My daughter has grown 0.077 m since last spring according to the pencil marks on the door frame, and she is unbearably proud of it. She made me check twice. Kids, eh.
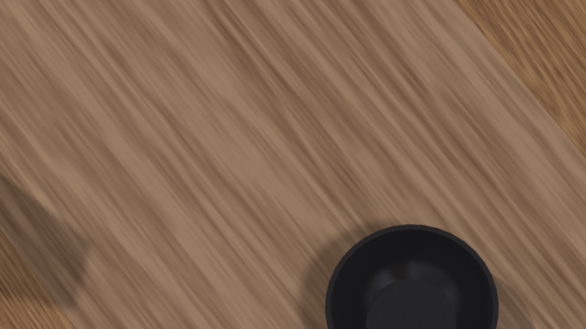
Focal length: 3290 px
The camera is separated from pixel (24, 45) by 1.94 m.
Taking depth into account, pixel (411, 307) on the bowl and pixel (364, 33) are 0.17 m apart.
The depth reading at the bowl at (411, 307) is 1.88 m.
